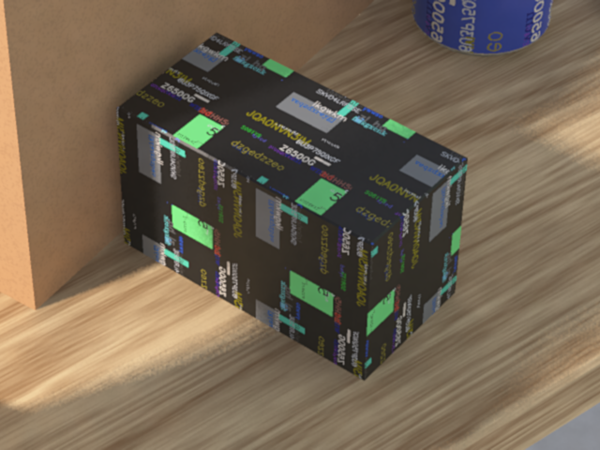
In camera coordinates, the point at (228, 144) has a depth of 81 cm.
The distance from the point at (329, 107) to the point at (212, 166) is 6 cm.
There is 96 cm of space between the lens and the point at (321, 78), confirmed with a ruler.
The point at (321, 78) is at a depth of 96 cm.
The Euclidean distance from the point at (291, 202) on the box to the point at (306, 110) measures 5 cm.
